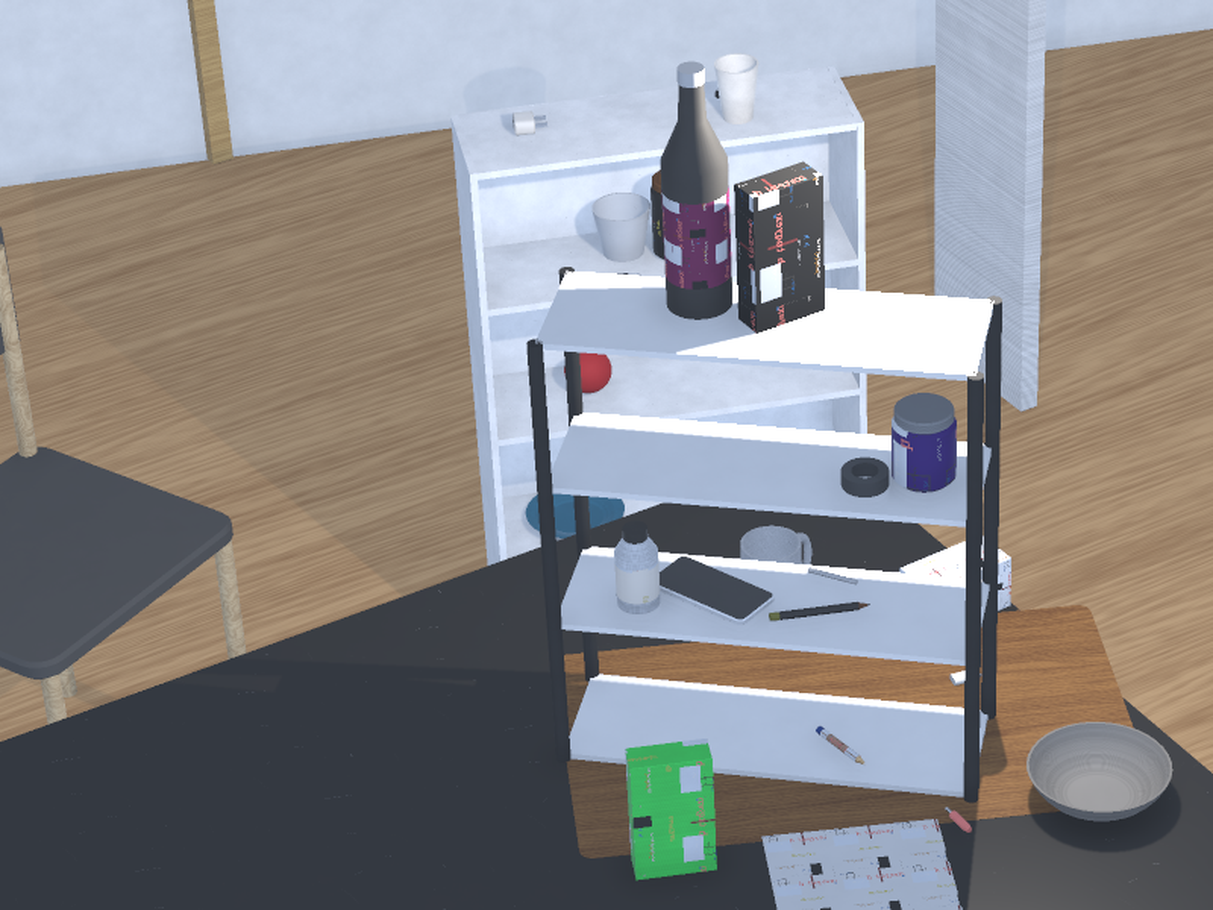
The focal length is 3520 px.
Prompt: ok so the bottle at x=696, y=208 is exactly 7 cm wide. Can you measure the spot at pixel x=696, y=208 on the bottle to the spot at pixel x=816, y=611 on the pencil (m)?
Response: 0.51 meters

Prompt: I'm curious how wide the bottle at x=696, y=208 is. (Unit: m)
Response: 0.07 meters

